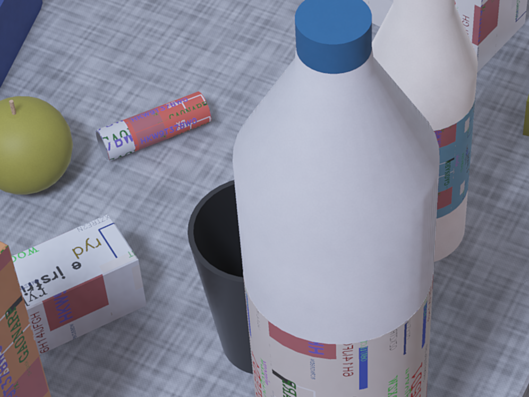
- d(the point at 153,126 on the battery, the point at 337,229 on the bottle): 35.9 cm
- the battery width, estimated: 2.1 cm
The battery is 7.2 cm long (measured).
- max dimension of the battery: 7.2 cm
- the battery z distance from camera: 95.9 cm
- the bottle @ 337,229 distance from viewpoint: 62.8 cm
